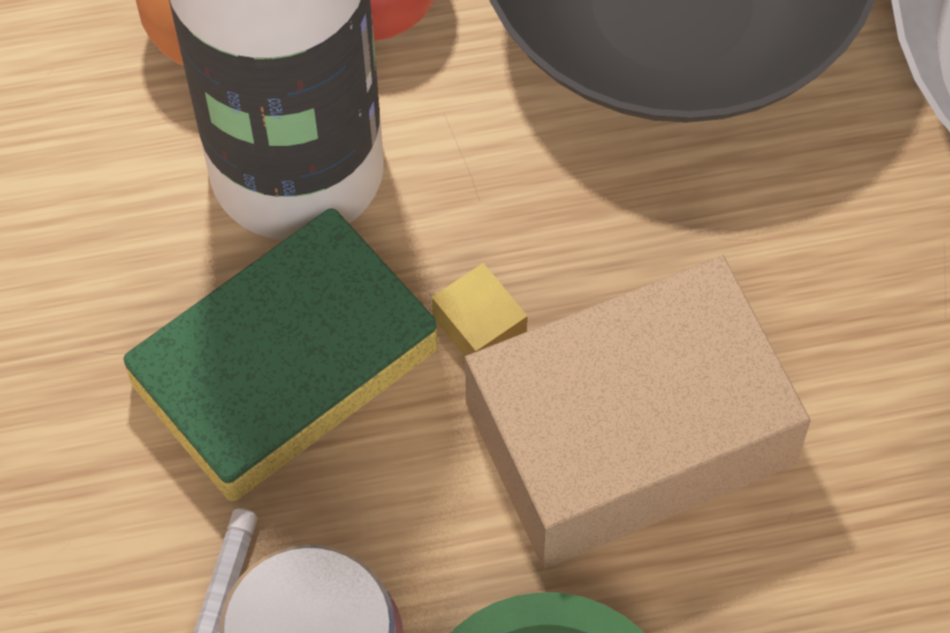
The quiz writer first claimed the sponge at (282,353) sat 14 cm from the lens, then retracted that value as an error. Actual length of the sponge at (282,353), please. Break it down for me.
Depth ≈ 97.2 cm
Opposite edges: (172, 433), (390, 269)
Apparent span = sqrt((390 - 172)^2 + (433 - 269)^2) = 273 px
Focal length ≈ 2380 px
Physical span = depth * apparent span / focal length = 97.2 * 273 / 2380 = 11.1 cm
